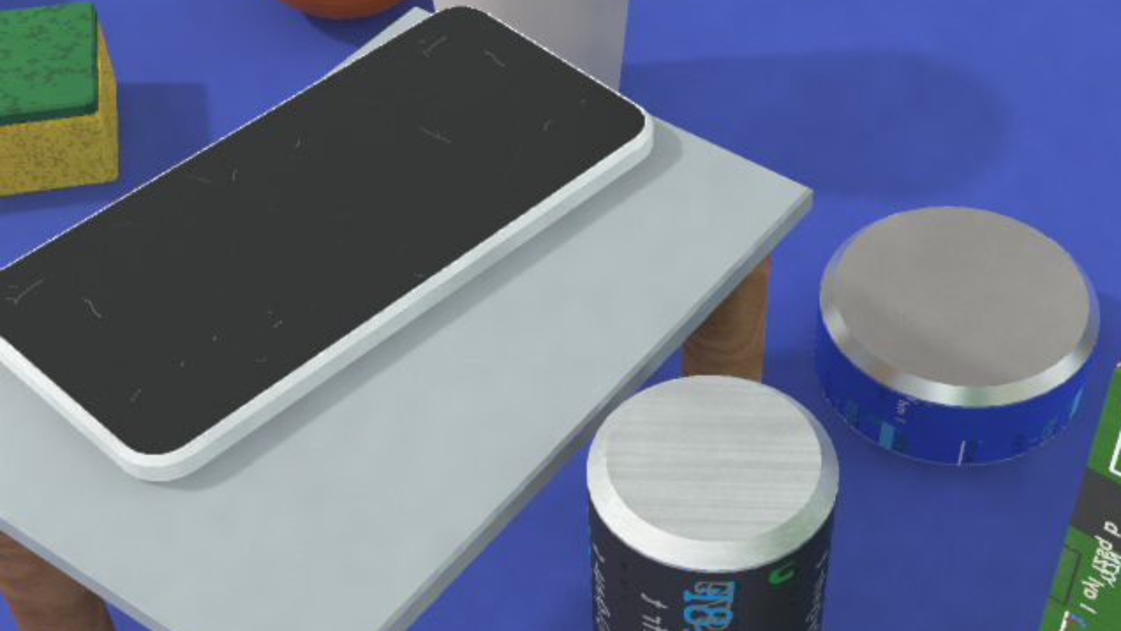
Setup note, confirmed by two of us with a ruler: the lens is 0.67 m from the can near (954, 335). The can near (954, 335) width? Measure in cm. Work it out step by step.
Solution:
Depth = 67.0 cm, as given
Endpoints: (816, 321), (1093, 351)
Apparent span = sqrt((1093 - 816)^2 + (351 - 321)^2) = 279 px
Focal length ≈ 1820 px
Real span = depth * apparent span / focal length = 67.0 * 279 / 1820 = 10.3 cm
